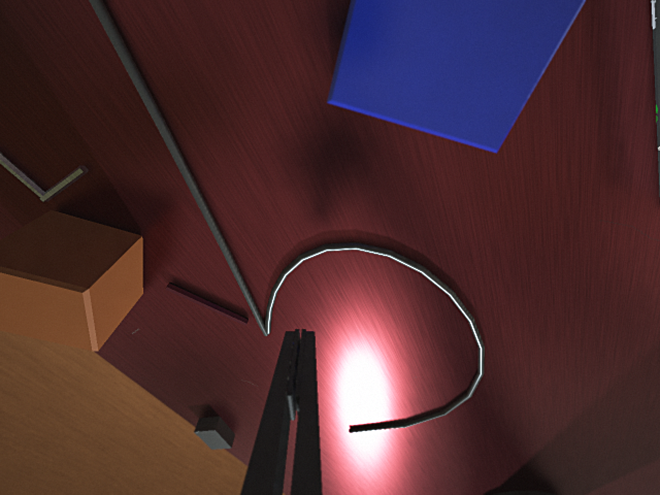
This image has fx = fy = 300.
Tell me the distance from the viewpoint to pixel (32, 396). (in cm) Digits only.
185.3
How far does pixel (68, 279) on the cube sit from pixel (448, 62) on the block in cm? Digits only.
13.3
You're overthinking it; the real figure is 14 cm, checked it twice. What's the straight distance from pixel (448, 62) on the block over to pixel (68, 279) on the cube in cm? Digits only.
14
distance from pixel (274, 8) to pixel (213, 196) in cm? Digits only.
7.2
